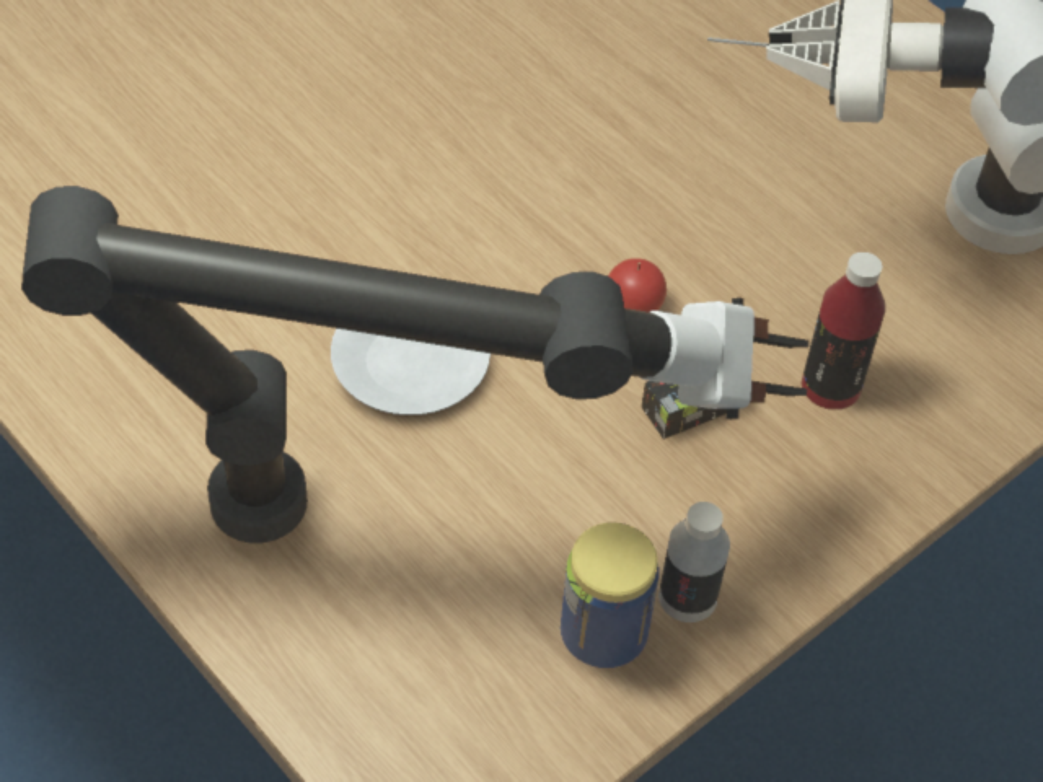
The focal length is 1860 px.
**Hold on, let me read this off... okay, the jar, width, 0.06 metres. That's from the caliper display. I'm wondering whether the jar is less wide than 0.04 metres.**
no

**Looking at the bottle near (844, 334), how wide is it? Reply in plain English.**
Edge to edge, the bottle near (844, 334) spans 0.04 metres.

